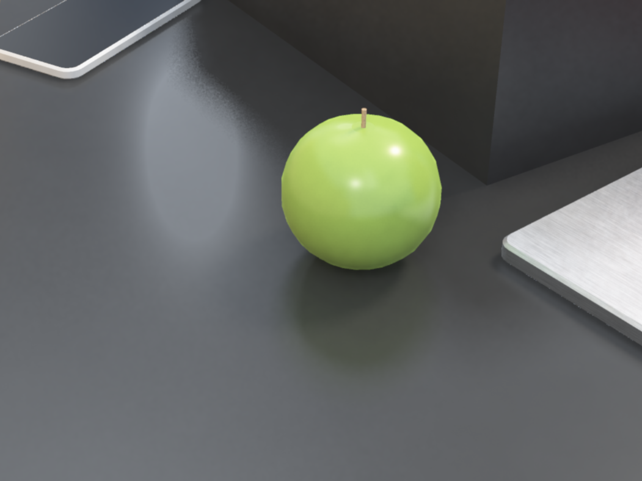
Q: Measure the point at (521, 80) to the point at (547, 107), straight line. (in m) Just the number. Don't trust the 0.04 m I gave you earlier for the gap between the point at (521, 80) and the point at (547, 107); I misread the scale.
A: 0.03
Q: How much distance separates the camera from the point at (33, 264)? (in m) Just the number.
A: 0.7
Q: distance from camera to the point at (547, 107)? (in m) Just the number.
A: 0.77
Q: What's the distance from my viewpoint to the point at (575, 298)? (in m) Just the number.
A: 0.67
